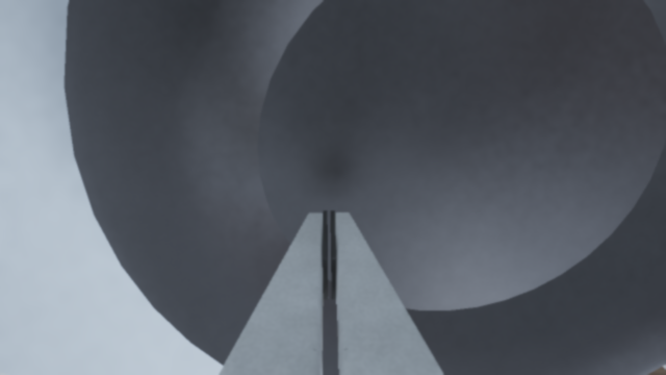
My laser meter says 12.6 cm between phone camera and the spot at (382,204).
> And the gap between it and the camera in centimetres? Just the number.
12.6
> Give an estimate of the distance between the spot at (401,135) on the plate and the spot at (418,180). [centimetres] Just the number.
1.6
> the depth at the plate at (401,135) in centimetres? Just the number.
11.5
